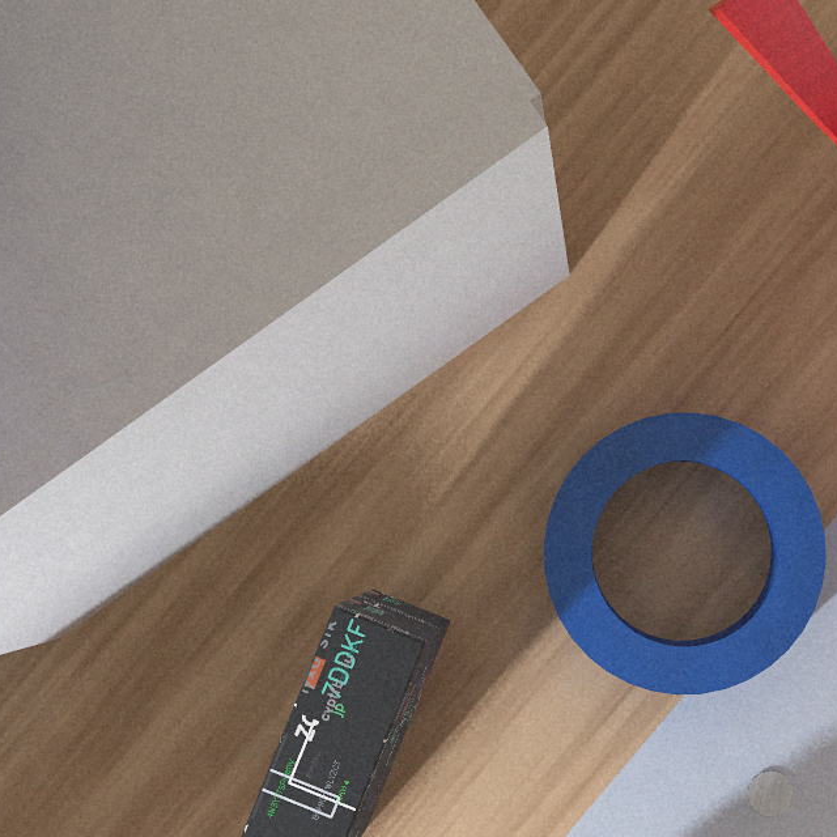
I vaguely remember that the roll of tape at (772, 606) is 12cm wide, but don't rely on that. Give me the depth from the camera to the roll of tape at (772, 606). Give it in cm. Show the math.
Actual span: about 11.4 cm
Edges: (544, 553), (824, 553)
Span in the image = 824 - 544 = 280 px
Focal length: about 2980 px
Distance = focal length * actual span / span in the image = 2980 * 11.4 / 280 = 121.3 cm
